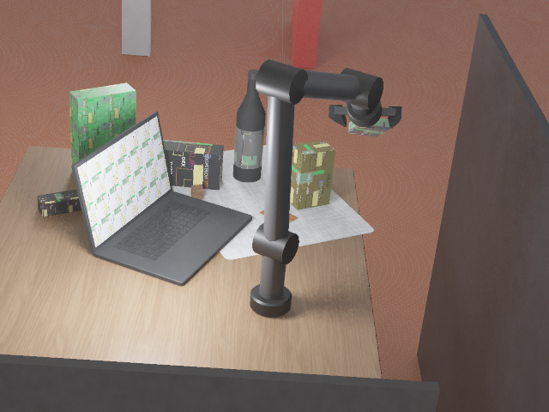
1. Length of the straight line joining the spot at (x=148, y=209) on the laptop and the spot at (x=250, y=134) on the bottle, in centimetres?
About 34 cm apart.
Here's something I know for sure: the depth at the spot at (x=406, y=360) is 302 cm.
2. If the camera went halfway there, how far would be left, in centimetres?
That comes to 151 cm.
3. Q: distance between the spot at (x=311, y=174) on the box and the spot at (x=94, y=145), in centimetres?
It comes to 56 cm.
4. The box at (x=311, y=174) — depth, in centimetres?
It's 246 cm away.
